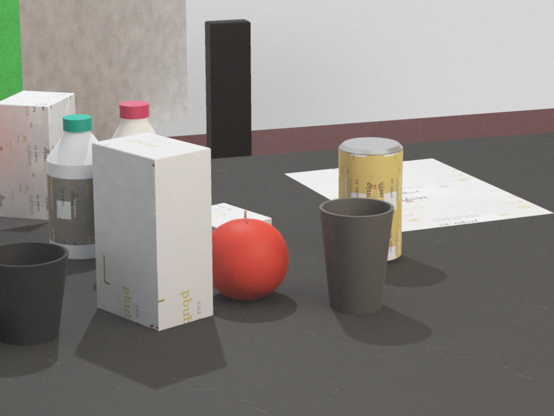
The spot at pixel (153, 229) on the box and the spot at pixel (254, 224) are 13cm apart.
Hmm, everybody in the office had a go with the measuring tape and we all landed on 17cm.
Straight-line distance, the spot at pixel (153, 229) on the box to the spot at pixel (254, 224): 17cm.
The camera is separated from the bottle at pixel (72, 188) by 228cm.
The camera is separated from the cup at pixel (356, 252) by 204cm.
